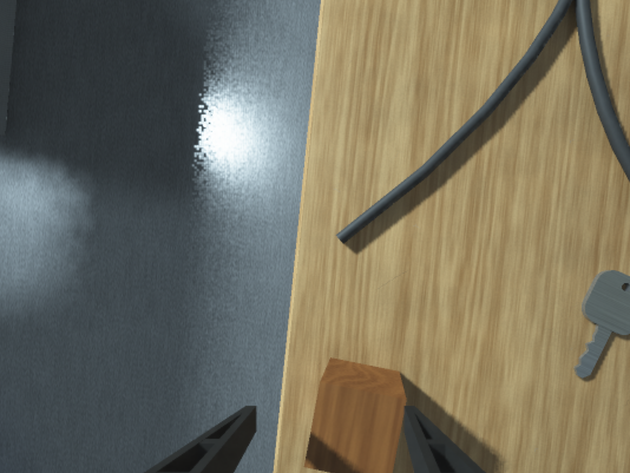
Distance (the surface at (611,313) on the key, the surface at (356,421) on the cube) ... 5.1 inches
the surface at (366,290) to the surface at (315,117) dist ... 3.5 inches
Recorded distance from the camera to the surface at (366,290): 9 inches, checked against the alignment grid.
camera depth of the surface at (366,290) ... 9 inches
